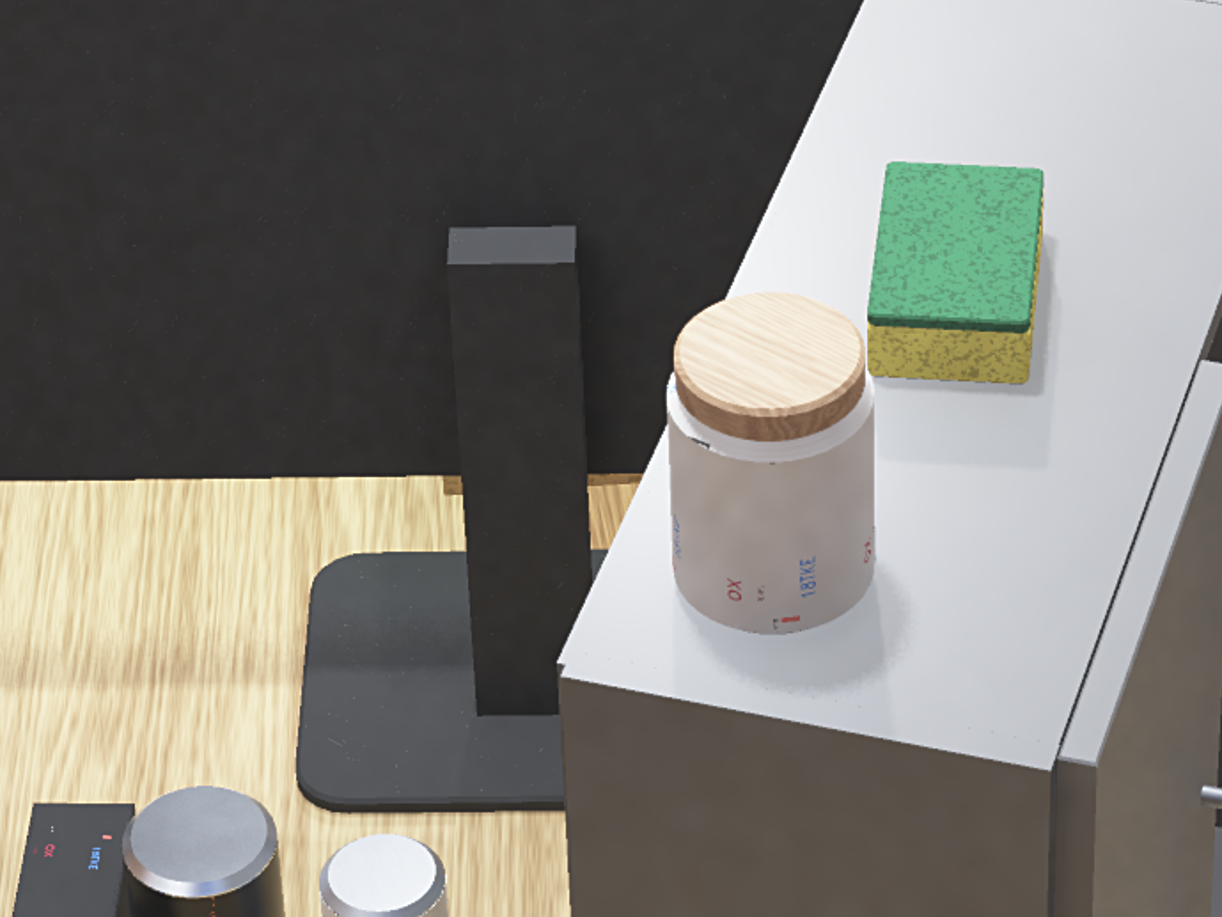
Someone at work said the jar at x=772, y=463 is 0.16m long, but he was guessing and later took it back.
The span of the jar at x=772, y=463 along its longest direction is 0.12m.
